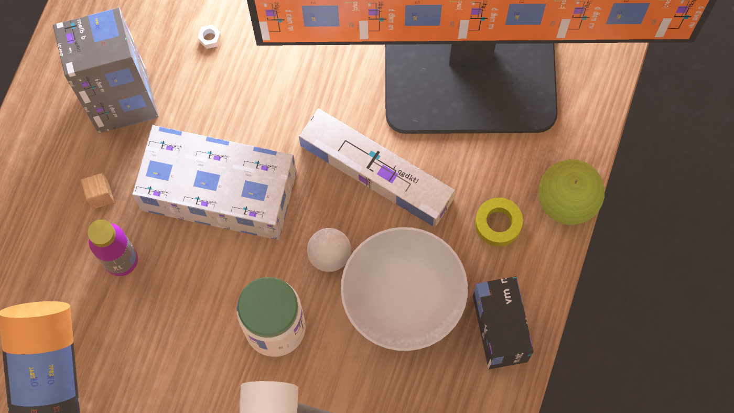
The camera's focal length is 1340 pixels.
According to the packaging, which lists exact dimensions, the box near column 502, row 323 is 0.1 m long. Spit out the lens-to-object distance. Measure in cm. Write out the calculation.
Physical size ≈ 10.0 cm (as stated)
Endpoints: (493, 280), (511, 364)
Size in the image = √((511 - 493)² + (364 - 280)²) = 86 px
Depth = focal length · physical size / size in the image = 1340 · 10.0 / 86 = 155.8 cm
